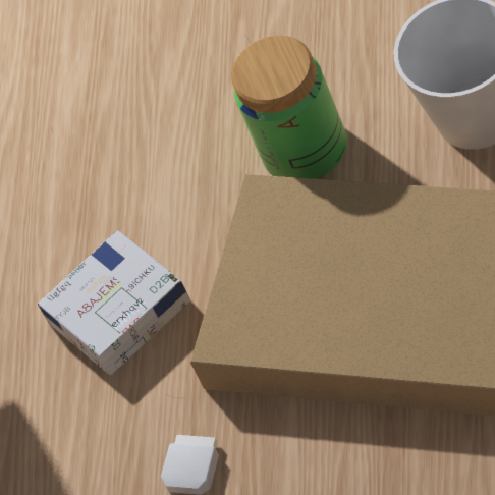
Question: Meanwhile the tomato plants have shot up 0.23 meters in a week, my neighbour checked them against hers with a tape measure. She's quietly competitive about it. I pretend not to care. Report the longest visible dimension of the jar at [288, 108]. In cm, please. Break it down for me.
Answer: Depth ≈ 239.4 cm
Opposite edges: (259, 39), (318, 179)
Size in pixels = √((318 - 259)² + (179 - 39)²) = 152 px
Focal length ≈ 3300 px
Actual size = depth × size in pixels / focal length = 239.4 × 152 / 3300 = 11.0 cm
